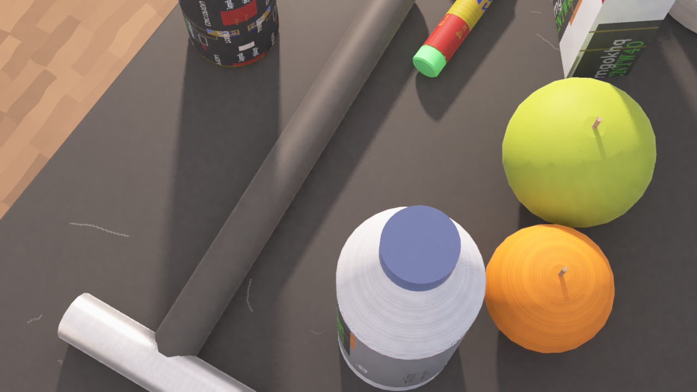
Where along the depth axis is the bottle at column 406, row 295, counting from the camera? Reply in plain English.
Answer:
Maybe 386mm.
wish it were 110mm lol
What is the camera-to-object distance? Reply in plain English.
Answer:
Its depth is about 386mm.
